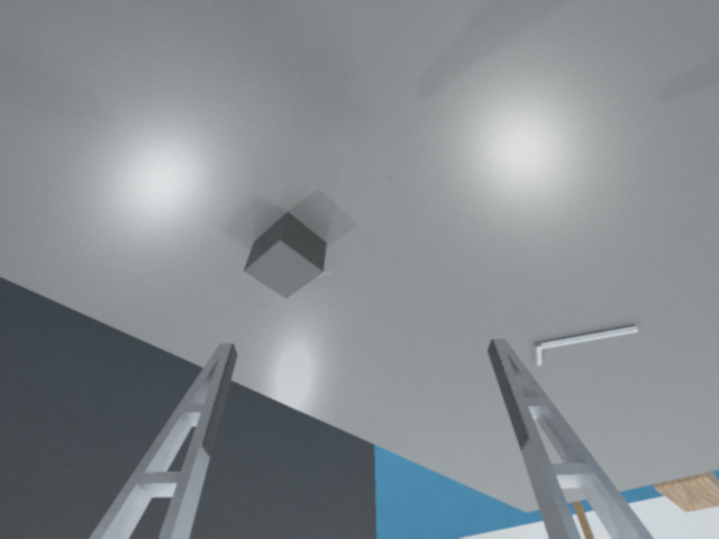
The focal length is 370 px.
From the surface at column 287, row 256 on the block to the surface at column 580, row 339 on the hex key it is 0.237 m.
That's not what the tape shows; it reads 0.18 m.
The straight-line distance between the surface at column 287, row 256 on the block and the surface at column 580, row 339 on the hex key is 0.18 m.
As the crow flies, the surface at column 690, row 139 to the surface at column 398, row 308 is 0.143 m.
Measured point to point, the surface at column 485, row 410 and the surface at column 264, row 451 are 0.375 m apart.
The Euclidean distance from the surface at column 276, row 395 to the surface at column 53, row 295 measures 0.15 m.
